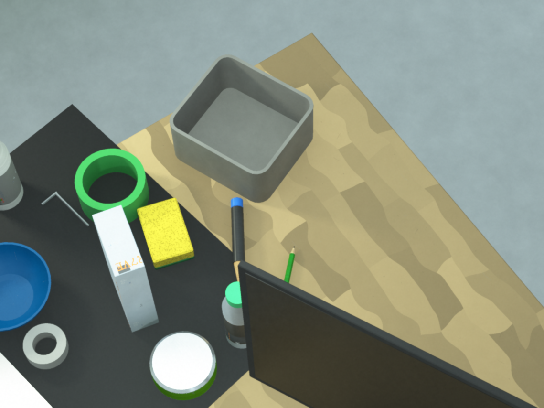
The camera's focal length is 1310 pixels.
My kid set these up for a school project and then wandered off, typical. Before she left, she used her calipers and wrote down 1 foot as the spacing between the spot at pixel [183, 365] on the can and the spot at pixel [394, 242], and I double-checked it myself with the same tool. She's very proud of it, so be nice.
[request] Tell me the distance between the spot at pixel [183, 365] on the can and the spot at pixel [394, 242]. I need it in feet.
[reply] 1 foot
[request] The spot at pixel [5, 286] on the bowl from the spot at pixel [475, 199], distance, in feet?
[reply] Around 3.2 feet
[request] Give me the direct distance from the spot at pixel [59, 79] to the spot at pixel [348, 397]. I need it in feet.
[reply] Around 4.1 feet
